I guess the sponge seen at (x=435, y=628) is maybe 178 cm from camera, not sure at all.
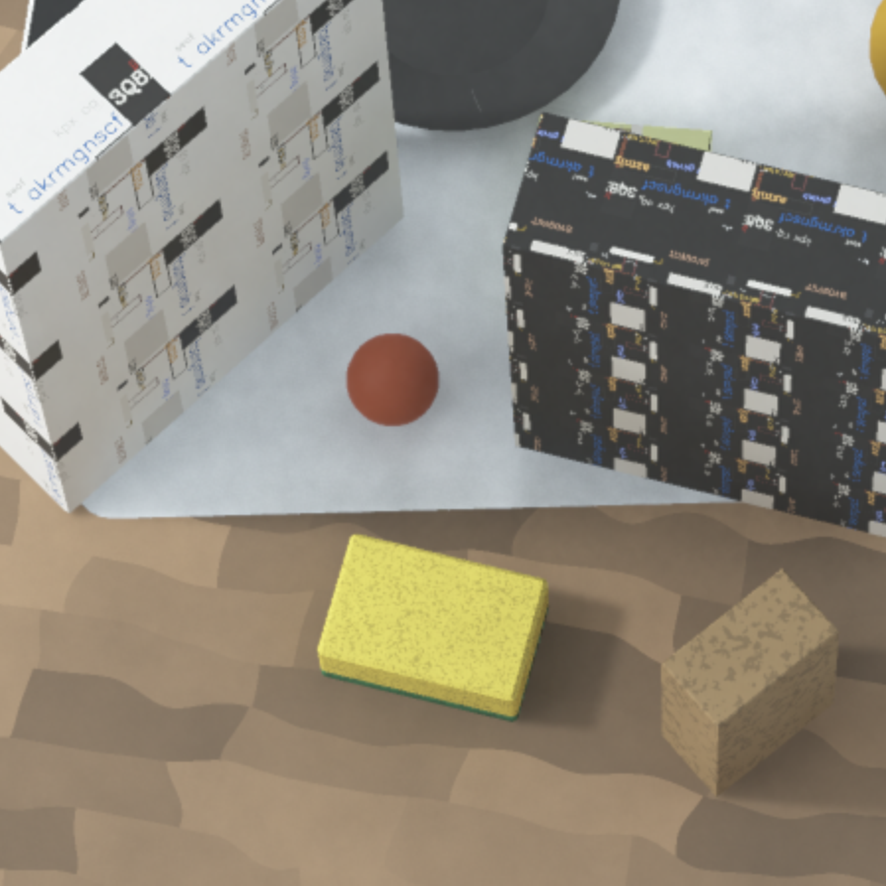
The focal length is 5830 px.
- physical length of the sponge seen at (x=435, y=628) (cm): 9
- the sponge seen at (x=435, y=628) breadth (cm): 6
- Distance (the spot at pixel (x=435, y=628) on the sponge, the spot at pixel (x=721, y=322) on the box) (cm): 21
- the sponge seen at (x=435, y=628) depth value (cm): 243
